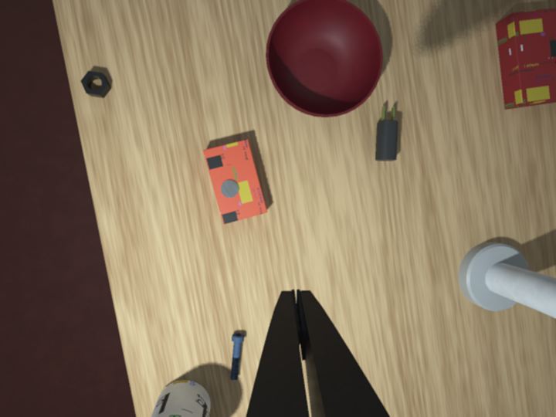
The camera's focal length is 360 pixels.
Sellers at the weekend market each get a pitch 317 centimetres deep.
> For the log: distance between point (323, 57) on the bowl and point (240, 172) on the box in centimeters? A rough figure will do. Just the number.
18
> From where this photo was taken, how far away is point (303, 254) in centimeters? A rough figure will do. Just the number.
46
